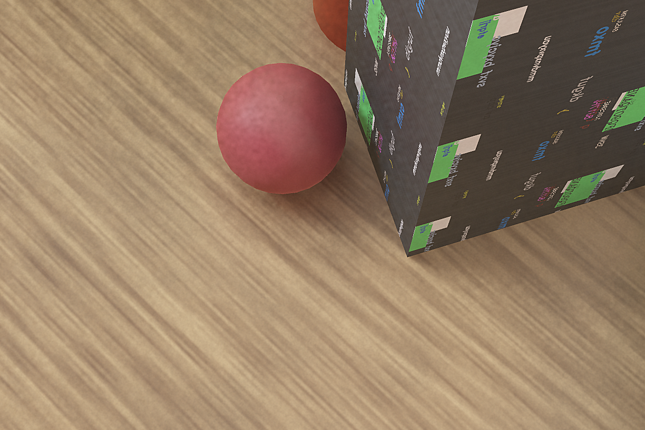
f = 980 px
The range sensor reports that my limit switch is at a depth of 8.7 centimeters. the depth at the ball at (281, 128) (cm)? 28
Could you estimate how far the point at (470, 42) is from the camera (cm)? 18.7
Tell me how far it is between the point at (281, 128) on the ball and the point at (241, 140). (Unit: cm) 1.3
